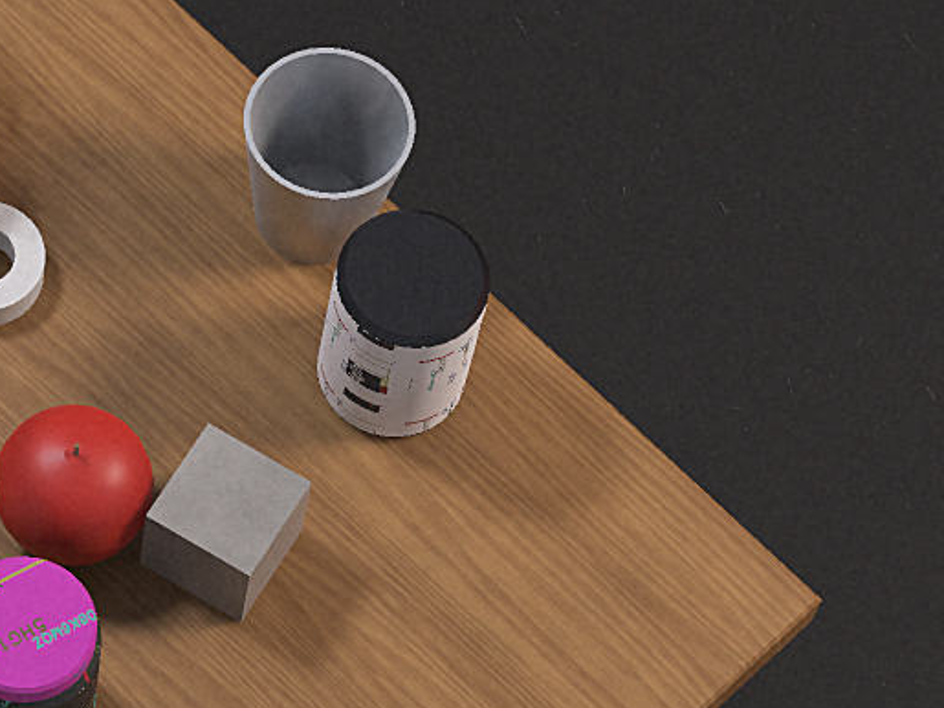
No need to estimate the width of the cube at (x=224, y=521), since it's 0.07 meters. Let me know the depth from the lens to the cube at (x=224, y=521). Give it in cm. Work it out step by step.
Real size = 7.0 cm (as stated)
Edges: (165, 487), (283, 556)
Apparent size = sqrt((283 - 165)^2 + (556 - 487)^2) = 137 px
Focal length ≈ 4420 px
Depth = focal length * real size / apparent size = 4420 * 7.0 / 137 = 225.8 cm
